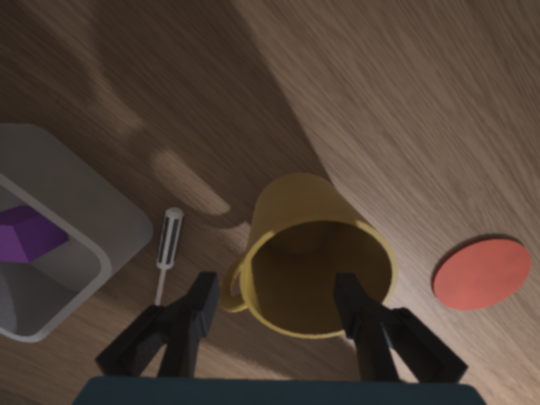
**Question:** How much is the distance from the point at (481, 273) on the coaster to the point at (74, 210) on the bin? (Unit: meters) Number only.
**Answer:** 0.372

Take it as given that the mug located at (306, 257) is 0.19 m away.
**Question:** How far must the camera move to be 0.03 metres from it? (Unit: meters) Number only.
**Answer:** 0.16

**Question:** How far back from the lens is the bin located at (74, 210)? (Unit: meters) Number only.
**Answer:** 0.141

